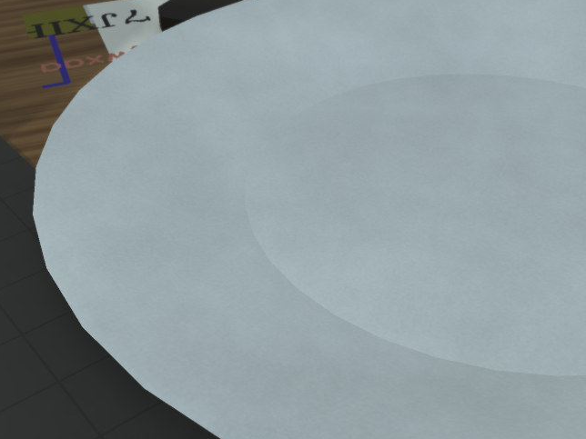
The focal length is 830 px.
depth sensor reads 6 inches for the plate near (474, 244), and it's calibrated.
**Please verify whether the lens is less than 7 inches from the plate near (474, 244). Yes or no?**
Yes

